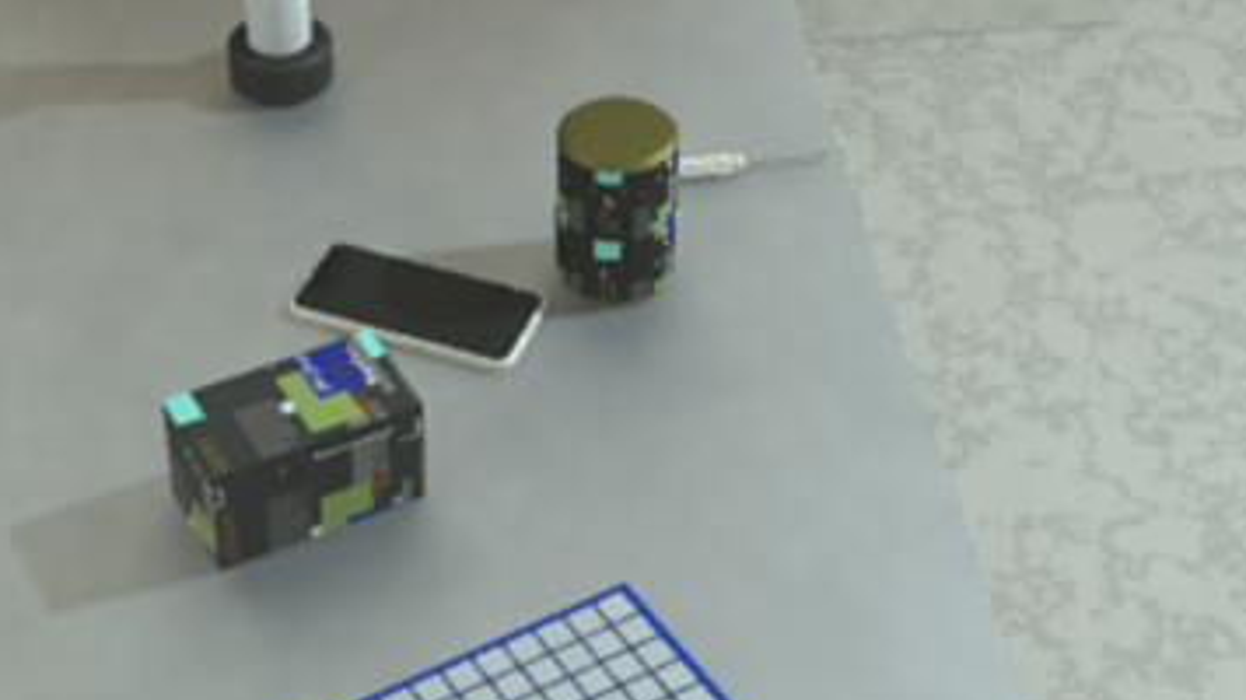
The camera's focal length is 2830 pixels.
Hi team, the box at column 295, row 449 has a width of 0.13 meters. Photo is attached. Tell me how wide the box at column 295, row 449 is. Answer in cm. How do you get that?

Real size = 13.0 cm (your figure)
No estimate is needed, so the answer is 13.0 cm.
